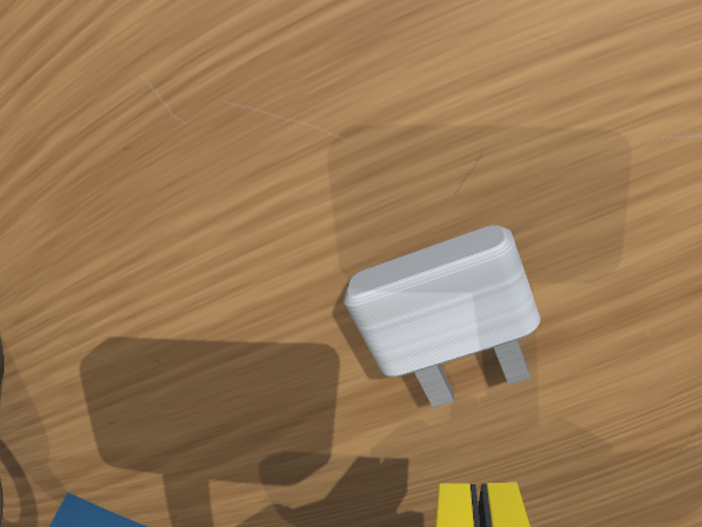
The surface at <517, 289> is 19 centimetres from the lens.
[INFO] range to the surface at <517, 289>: 19 centimetres.
